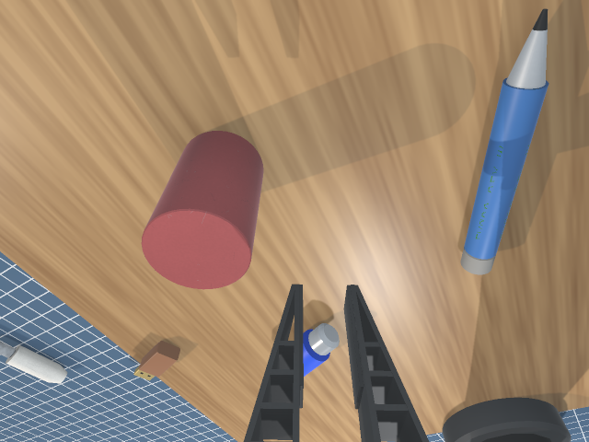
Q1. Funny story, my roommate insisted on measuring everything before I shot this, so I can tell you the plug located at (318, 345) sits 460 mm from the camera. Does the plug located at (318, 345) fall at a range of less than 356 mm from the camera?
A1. no

